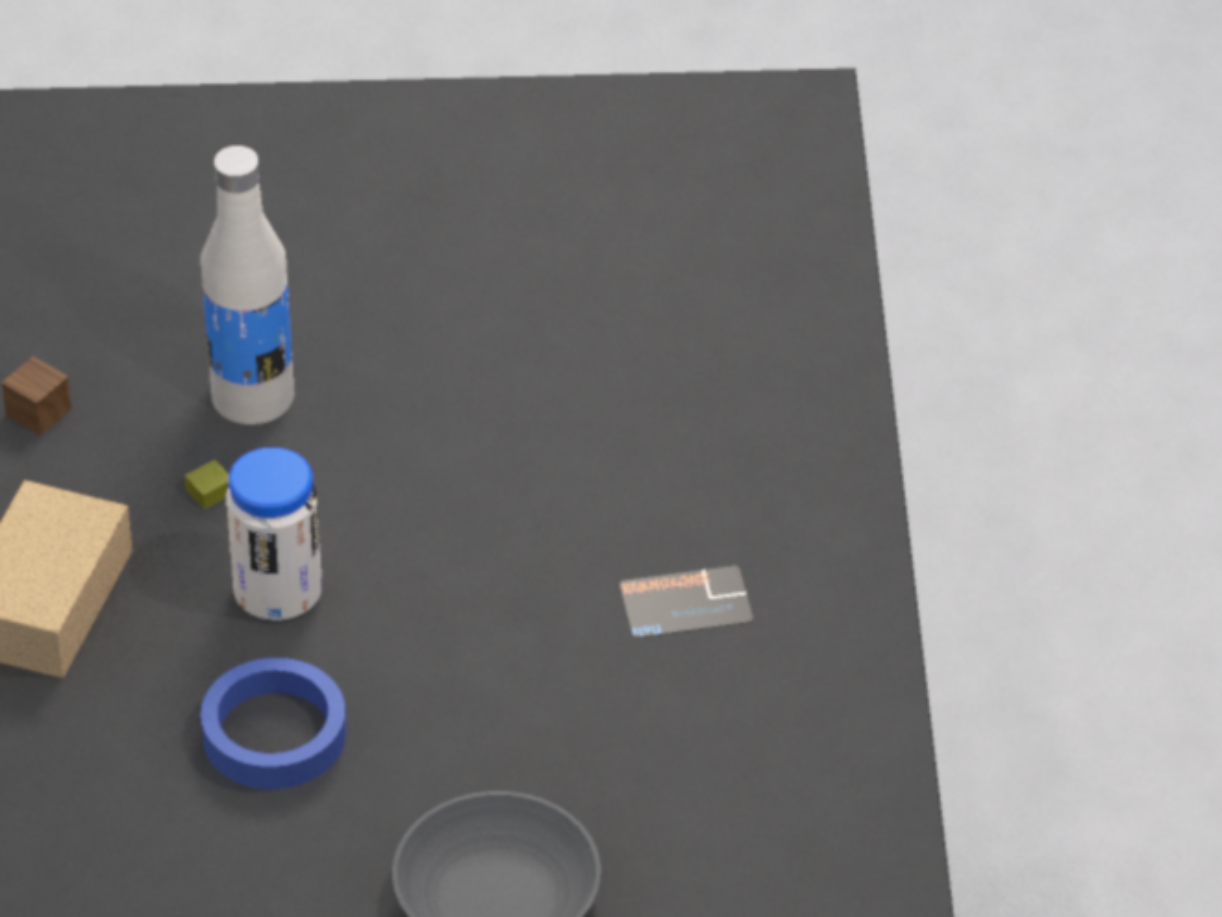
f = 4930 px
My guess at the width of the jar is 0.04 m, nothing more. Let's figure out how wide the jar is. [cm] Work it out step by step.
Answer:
Depth: about 339.9 cm
Opposite edges: (231, 536), (318, 531)
Apparent size = sqrt((318 - 231)^2 + (536 - 531)^2) = 87 px
Actual size = depth * apparent size / focal length = 339.9 * 87 / 4930 = 6.0 cm
